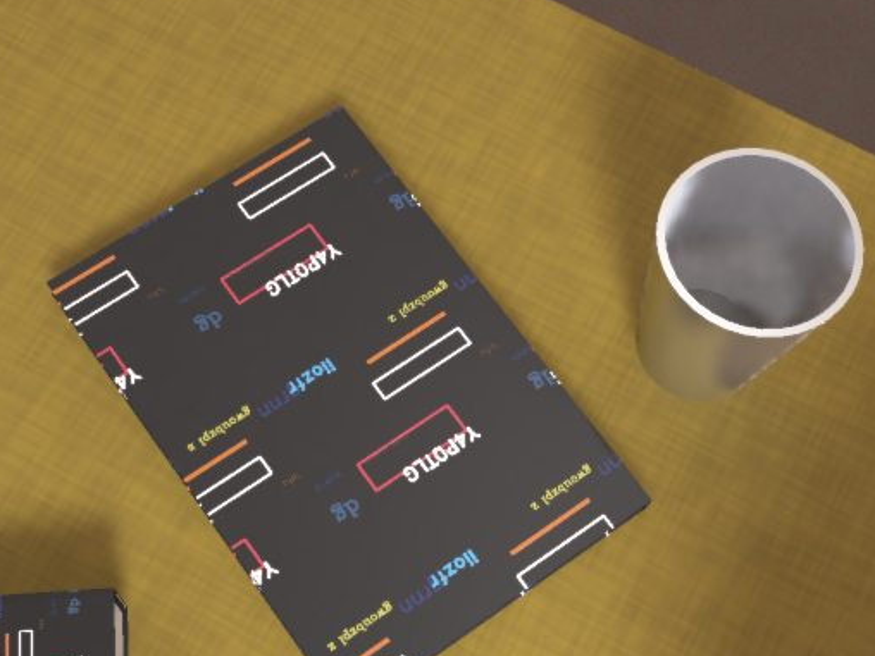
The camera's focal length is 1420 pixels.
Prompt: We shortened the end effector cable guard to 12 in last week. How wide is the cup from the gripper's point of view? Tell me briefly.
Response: 4 in, roughly.

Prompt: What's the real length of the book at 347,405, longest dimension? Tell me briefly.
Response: Looks like 8.7 in.

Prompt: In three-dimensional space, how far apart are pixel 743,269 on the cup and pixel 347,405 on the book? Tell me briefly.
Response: Approximately 6.9 in.

